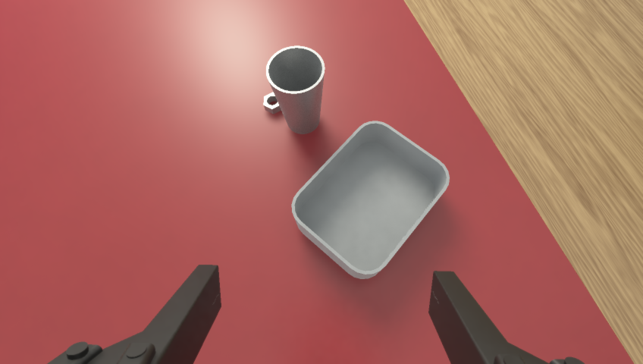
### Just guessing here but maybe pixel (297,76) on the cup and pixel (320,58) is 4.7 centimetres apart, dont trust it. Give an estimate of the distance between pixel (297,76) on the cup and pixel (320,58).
5.8 centimetres

